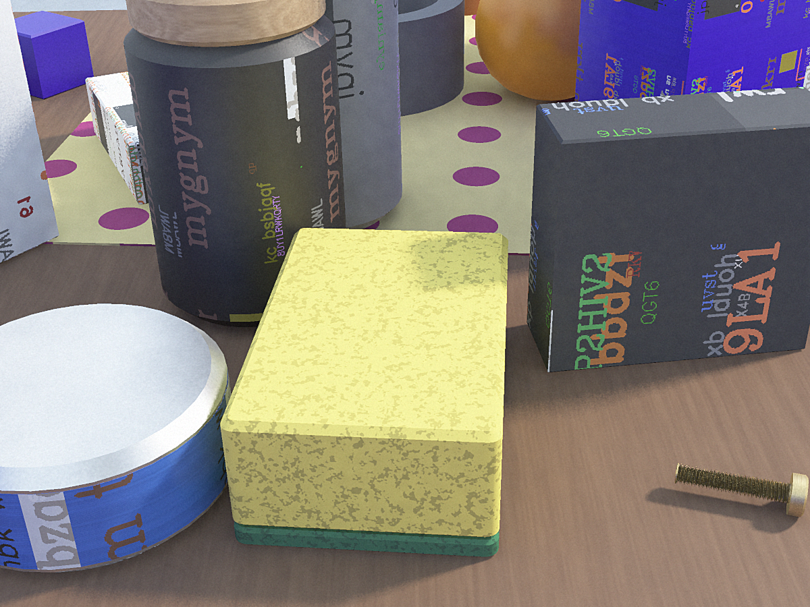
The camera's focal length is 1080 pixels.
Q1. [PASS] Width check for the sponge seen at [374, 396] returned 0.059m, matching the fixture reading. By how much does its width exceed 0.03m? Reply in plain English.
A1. That comes to 0.029m.

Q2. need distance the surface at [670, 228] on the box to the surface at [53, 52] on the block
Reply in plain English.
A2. I get 0.323m.

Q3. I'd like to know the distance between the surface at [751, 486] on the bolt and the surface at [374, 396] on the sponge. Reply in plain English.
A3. Straight line: 0.09m.

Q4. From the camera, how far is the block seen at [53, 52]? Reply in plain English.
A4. That's 0.49m.

